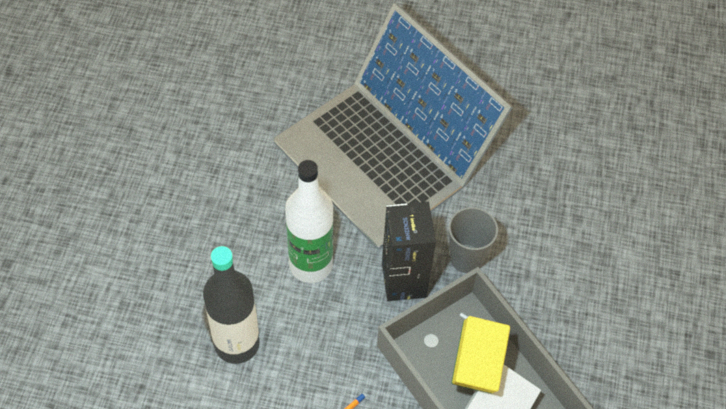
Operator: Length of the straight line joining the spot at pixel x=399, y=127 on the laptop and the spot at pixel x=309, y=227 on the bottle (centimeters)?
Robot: About 40 cm.
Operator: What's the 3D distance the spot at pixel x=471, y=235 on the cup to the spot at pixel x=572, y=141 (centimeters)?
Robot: About 30 cm.
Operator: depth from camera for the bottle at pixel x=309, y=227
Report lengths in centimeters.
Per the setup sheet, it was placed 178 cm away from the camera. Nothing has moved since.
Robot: 178 cm.
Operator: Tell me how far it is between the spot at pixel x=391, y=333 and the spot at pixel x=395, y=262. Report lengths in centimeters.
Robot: About 13 cm.
